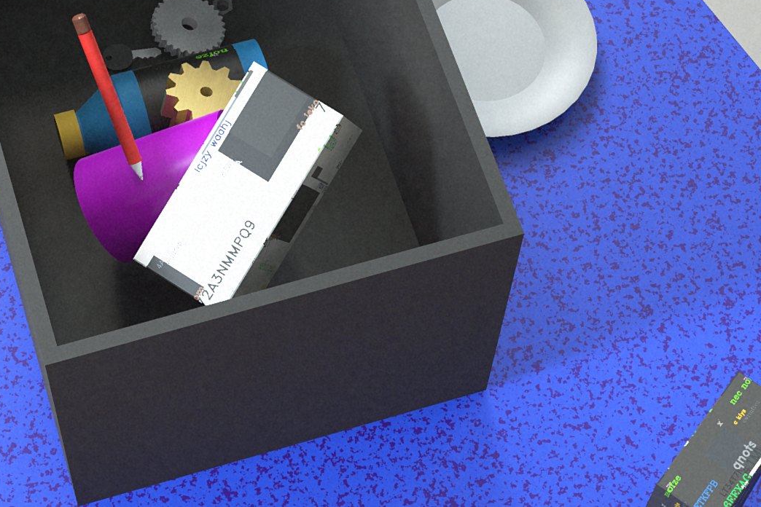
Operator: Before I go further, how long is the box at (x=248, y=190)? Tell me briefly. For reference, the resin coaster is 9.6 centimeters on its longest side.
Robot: close to 12.9 centimeters
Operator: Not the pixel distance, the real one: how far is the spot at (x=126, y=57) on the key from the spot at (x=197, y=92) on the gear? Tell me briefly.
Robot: Approximately 12.3 centimeters.
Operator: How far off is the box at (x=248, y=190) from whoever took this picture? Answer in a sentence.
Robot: Its depth is about 119.6 centimeters.
